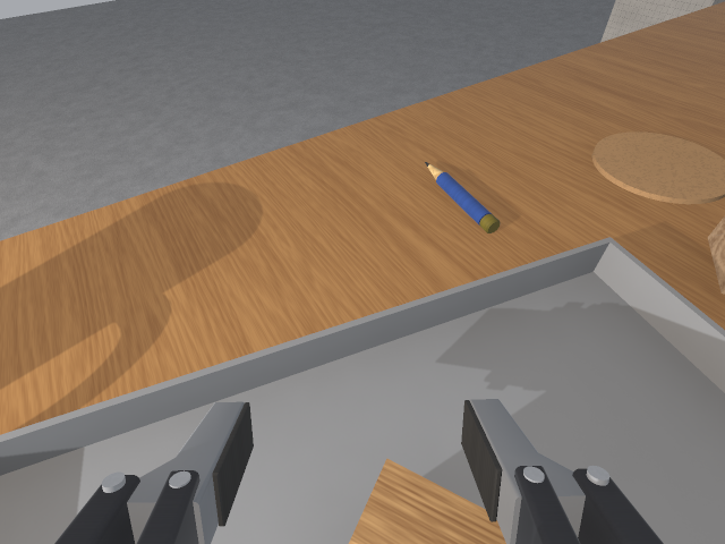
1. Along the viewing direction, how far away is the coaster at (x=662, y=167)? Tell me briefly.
That's 29.7 cm.
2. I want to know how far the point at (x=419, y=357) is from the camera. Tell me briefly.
19.5 cm.
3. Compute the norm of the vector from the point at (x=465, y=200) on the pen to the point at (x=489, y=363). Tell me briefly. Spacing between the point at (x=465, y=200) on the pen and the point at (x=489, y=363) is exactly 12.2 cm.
It's 12.2 cm.
